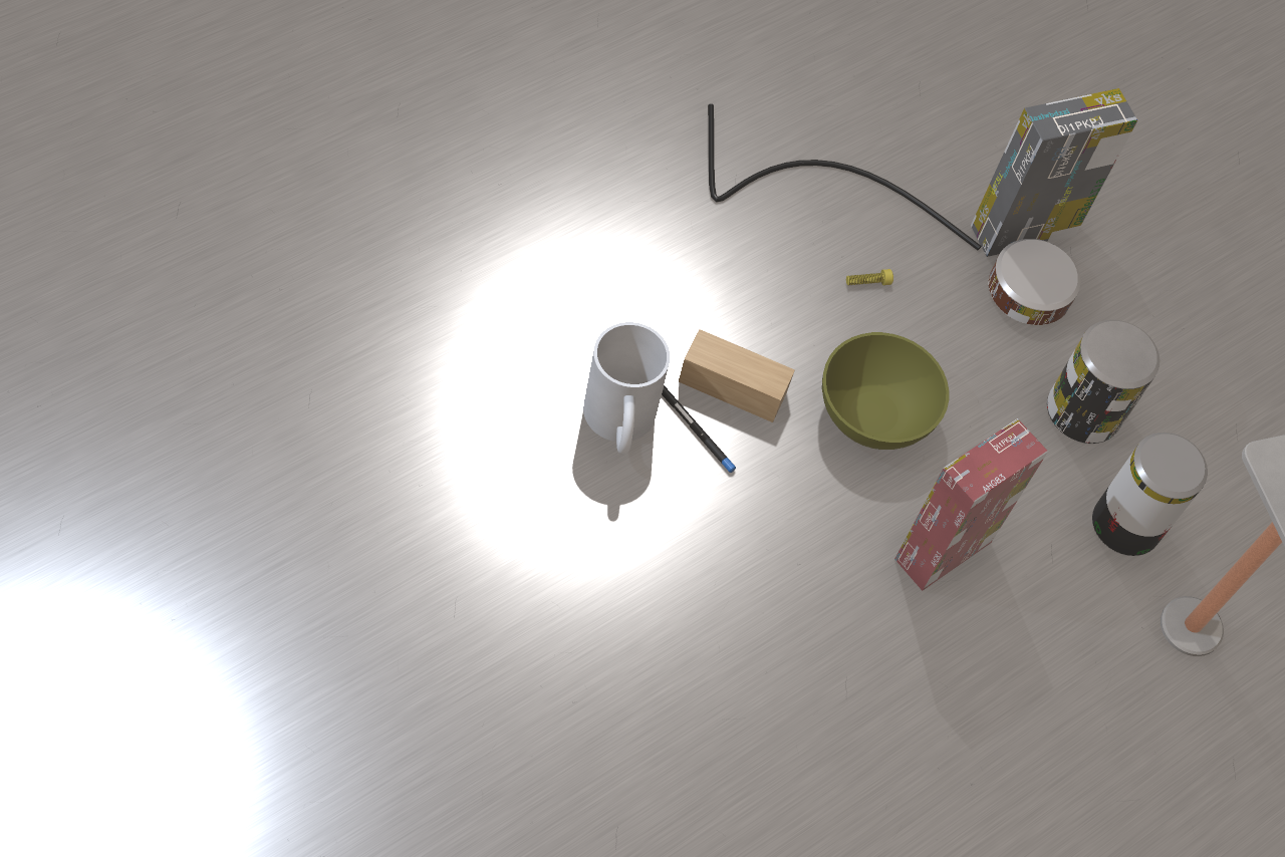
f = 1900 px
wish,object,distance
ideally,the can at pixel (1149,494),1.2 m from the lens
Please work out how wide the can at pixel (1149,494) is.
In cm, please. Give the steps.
Distance from the camera ≈ 167.3 cm
Edge pixels: (1119, 471), (1179, 516)
Apparent size = √((1179 − 1119)² + (516 − 471)²) = 75 px
Real size = distance from the camera × apparent size ÷ focal length = 167.3 × 75 ÷ 1900 = 6.6 cm
